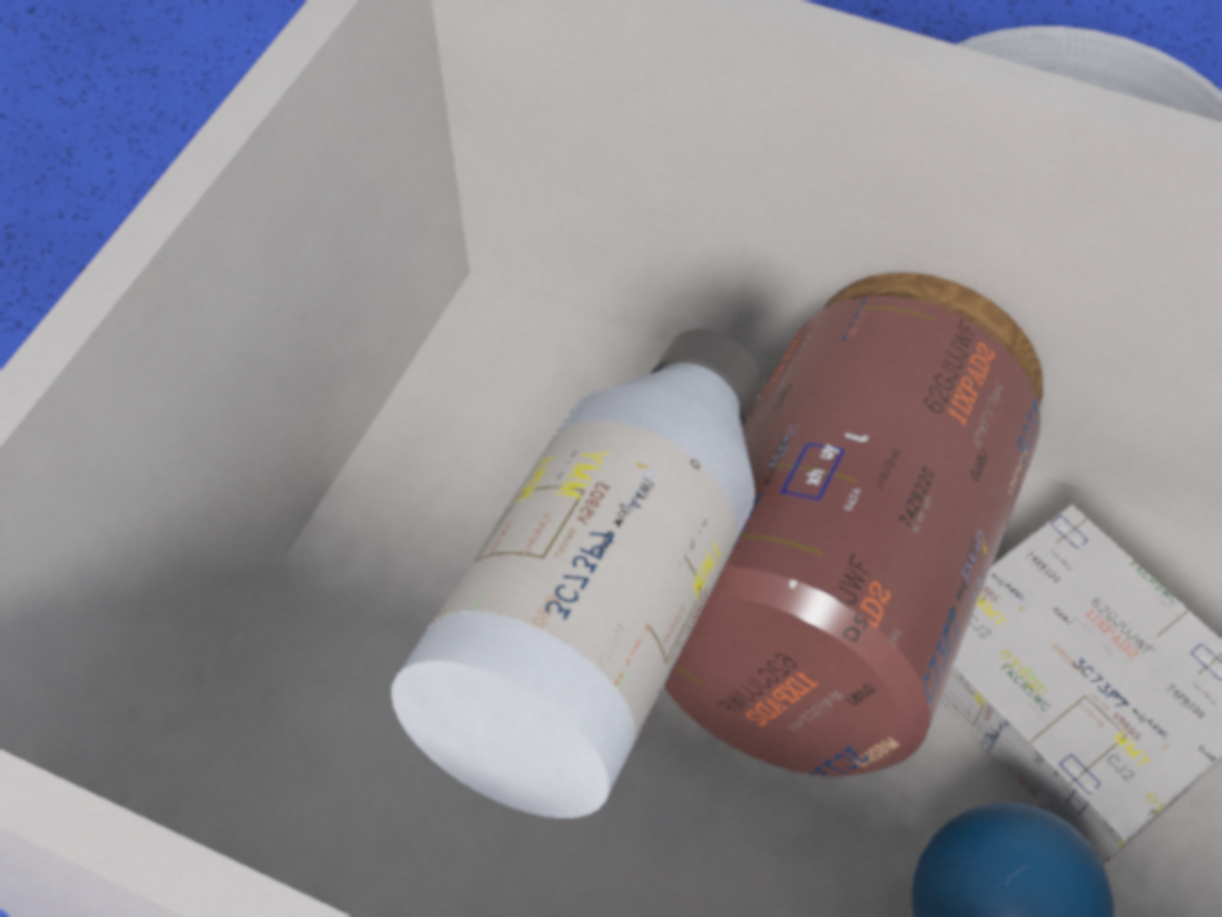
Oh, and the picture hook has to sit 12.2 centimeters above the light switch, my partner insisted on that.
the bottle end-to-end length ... 14.2 centimeters
